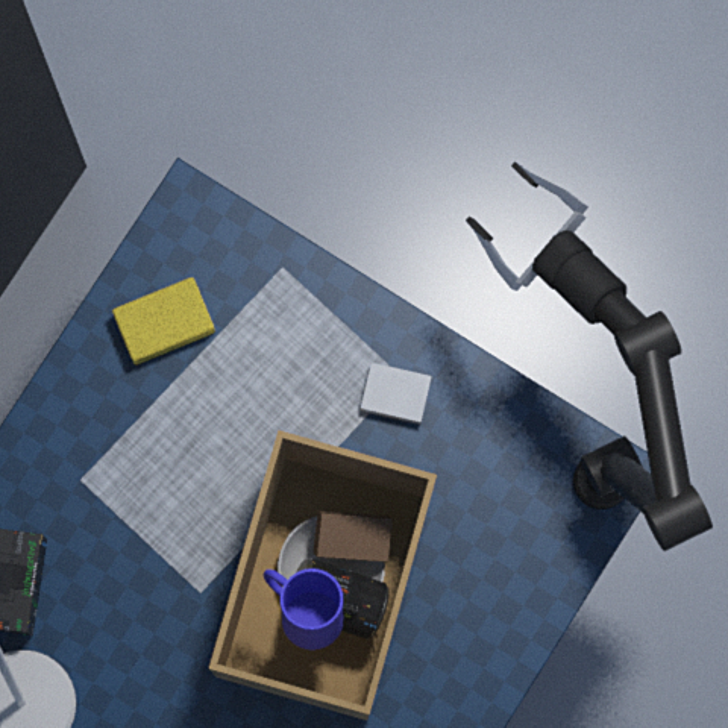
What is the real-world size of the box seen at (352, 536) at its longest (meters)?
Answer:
0.09 m.
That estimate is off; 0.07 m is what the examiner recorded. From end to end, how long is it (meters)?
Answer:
0.07 m.
